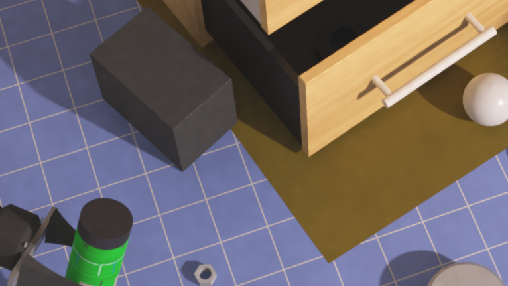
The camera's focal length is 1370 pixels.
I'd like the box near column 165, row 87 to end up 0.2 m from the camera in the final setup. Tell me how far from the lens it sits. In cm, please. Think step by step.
Physical span ≈ 15.9 cm
Edge pixels: (110, 36), (220, 137)
Apparent span = sqrt((220 - 110)^2 + (137 - 36)^2) = 149 px
Distance = focal length * physical span / apparent span = 1370 * 15.9 / 149 = 146.2 cm
